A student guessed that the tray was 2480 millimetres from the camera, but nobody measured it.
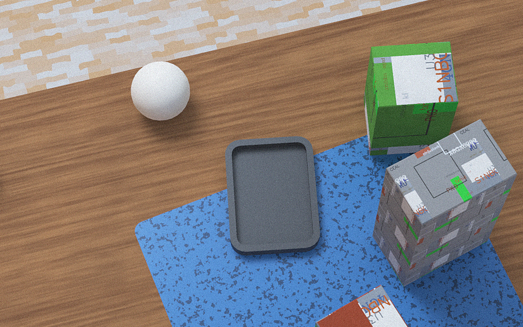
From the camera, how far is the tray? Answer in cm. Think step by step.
Actual size ≈ 8.4 cm
Edge pixels: (227, 198), (316, 192)
Apparent size = √((316 - 227)² + (198 - 192)²) = 89 px
Focal length ≈ 1380 px
Depth = focal length × actual size / apparent size = 1380 × 8.4 / 89 = 130.2 cm
